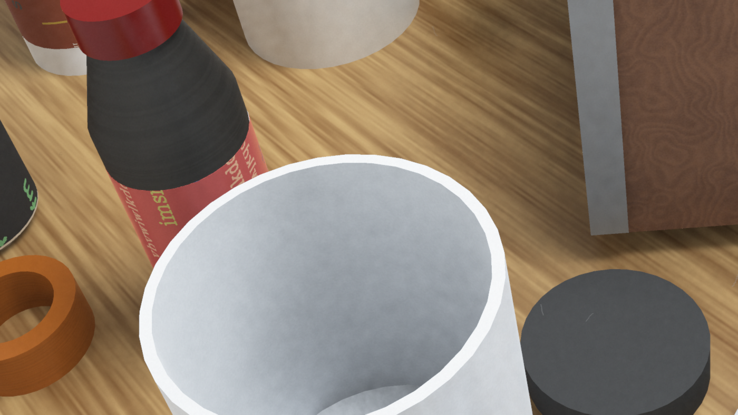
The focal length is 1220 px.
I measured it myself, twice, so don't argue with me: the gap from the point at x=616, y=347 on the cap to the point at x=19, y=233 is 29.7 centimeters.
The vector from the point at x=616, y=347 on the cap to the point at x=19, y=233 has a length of 29.7 centimeters.
